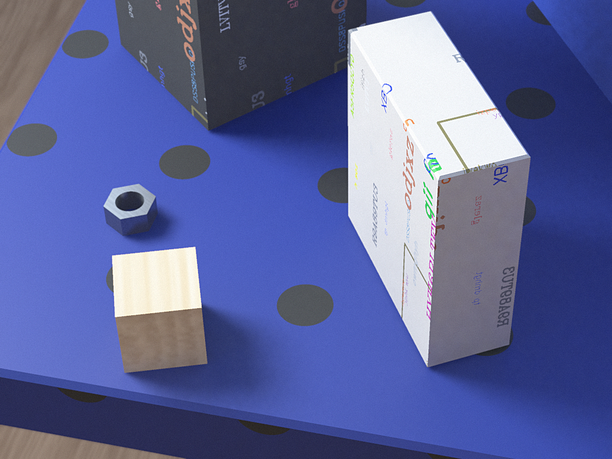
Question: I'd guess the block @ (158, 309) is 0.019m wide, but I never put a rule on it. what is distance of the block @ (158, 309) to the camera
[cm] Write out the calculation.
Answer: Physical span ≈ 2.6 cm
Opposite edges: (115, 314), (201, 305)
Apparent span = √((201 − 115)² + (314 − 305)²) = 86 px
Focal length ≈ 1480 px
Distance from the camera = focal length × physical span / apparent span = 1480 × 2.6 / 86 = 44.7 cm
